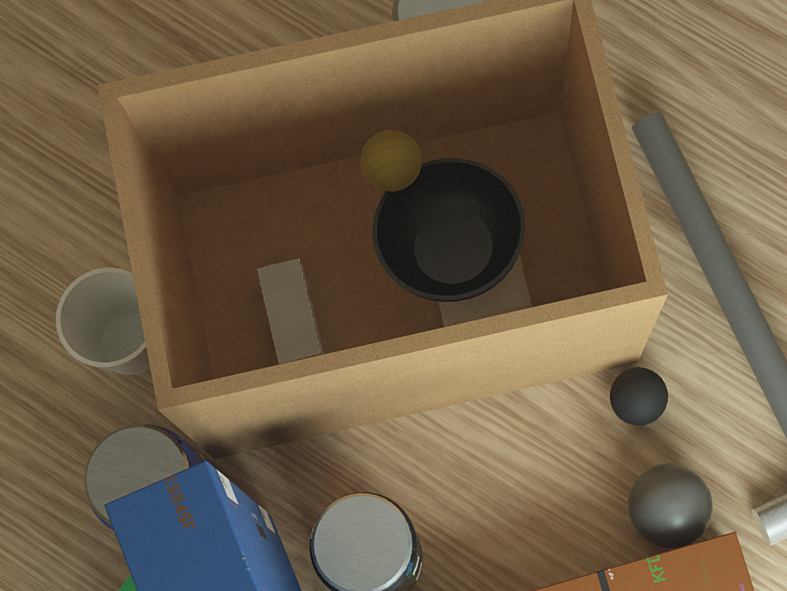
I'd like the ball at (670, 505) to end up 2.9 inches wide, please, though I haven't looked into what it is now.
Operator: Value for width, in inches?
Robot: 2.2 inches
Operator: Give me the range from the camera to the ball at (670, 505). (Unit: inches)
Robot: 46.5 inches
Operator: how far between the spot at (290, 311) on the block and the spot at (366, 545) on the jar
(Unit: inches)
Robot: 7.9 inches
